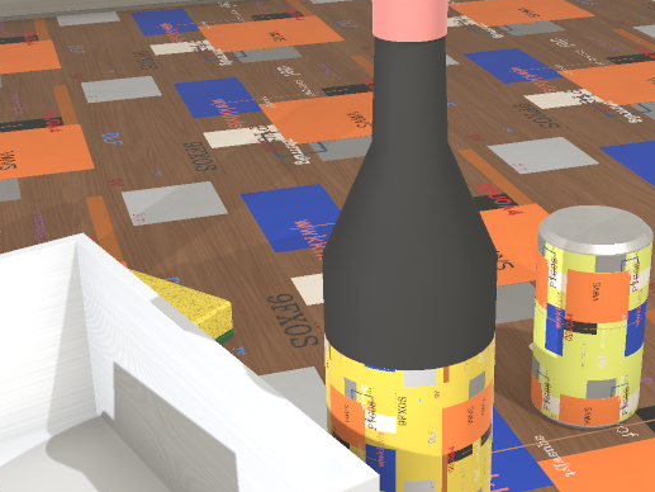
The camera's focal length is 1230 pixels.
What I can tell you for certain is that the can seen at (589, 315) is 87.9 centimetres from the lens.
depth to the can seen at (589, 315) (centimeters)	87.9
